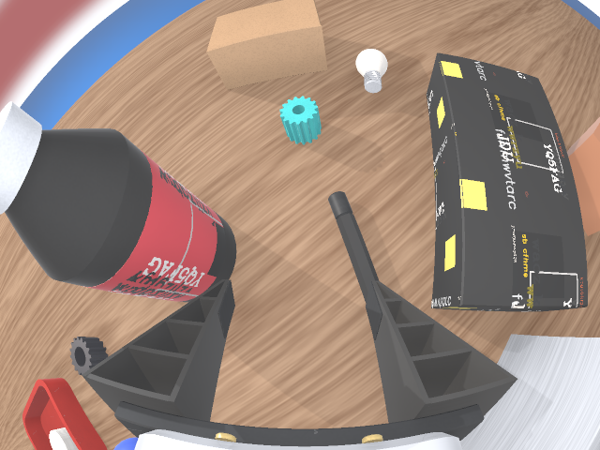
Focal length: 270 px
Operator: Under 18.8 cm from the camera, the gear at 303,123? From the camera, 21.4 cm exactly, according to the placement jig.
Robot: No.
